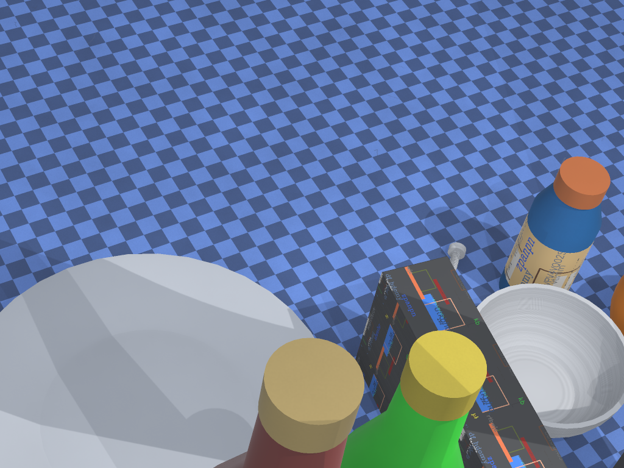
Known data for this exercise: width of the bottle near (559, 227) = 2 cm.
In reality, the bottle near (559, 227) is 2 cm wide.
